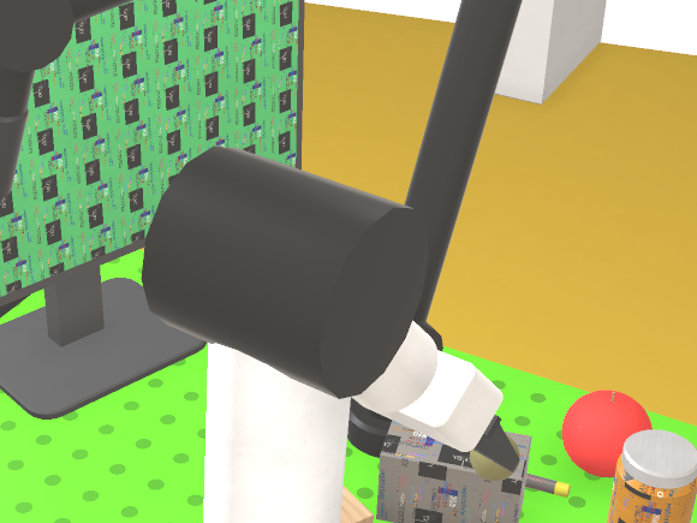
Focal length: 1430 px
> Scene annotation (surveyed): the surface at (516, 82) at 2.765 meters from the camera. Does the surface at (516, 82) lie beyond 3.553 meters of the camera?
no
